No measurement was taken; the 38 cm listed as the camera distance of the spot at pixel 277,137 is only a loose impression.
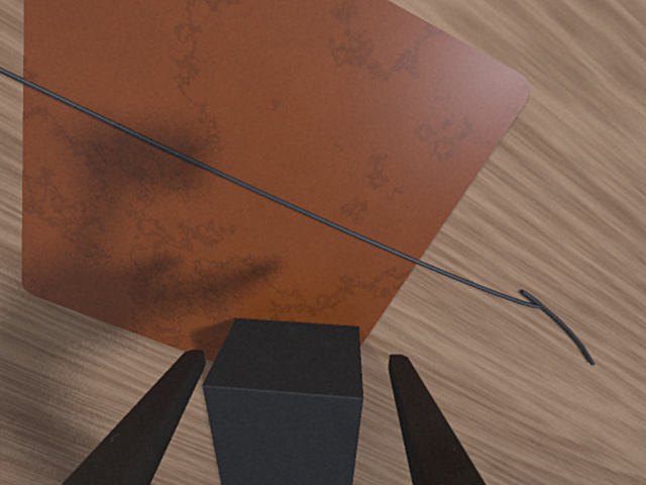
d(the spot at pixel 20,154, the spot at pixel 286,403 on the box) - 23 cm
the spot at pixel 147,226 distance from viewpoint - 21 cm
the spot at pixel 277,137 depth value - 18 cm
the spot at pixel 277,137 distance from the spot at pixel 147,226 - 11 cm
